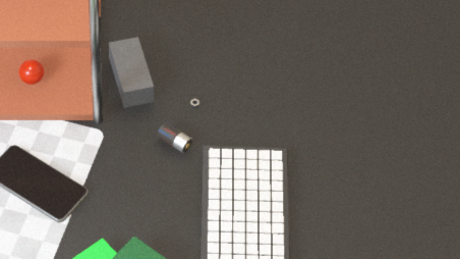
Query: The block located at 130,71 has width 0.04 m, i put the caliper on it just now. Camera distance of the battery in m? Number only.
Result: 1.89
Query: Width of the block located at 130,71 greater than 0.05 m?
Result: nope
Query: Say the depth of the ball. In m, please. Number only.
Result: 1.93
